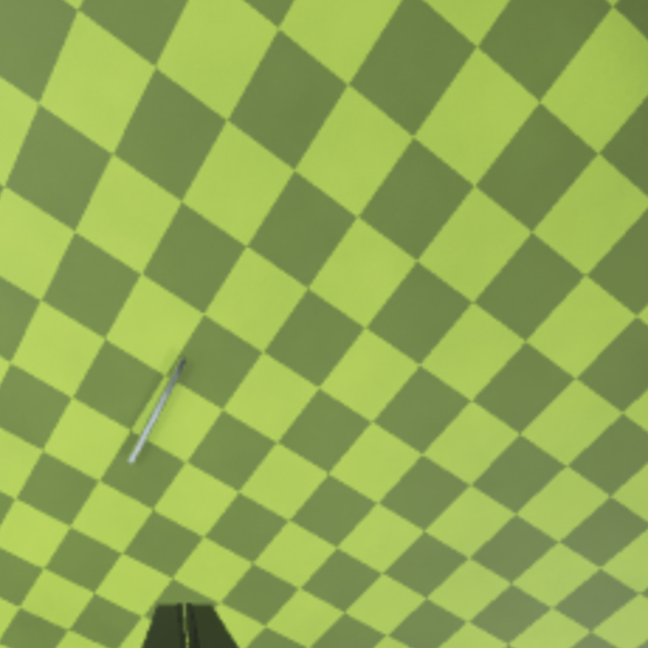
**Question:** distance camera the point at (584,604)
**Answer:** Close to 325 millimetres.

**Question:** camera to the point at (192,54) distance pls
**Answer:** Roughly 228 millimetres from the viewpoint.

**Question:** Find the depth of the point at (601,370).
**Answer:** 294 millimetres.

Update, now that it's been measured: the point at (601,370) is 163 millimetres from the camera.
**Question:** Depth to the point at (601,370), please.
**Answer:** Depth: 163 millimetres.

